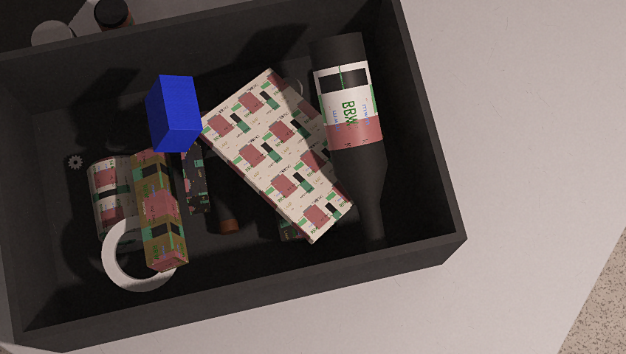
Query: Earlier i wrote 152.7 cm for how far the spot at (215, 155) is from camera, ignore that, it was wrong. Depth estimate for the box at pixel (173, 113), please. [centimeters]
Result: 115.6 cm
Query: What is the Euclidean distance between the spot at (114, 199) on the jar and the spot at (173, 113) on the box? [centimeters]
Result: 20 cm
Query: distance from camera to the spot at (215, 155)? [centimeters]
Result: 132.2 cm
